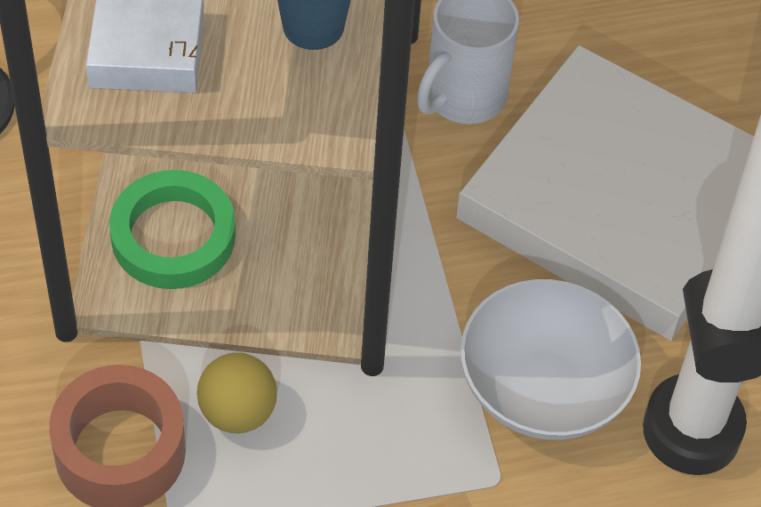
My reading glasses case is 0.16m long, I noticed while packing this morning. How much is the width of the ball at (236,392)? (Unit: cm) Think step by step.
Depth ≈ 160.9 cm
Endpoints: (197, 392), (276, 392)
Size in the image = 276 − 197 = 79 px
Focal length ≈ 1960 px
True size = depth × size in the image ÷ focal length = 160.9 × 79 ÷ 1960 = 6.5 cm
